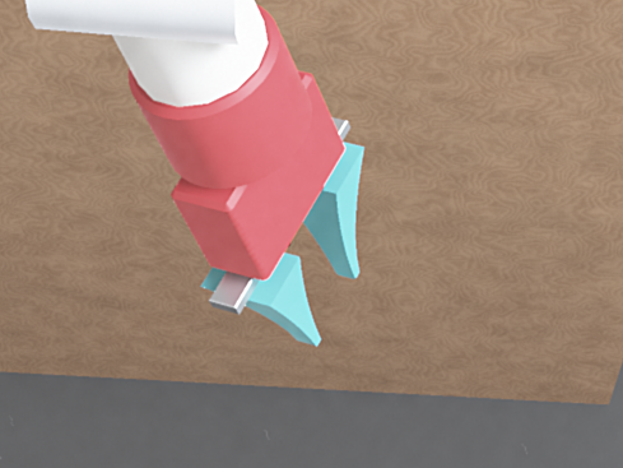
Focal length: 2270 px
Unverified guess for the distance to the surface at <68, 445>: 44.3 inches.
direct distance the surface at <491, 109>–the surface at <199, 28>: 25.4 inches.
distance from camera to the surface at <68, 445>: 82.6 inches.
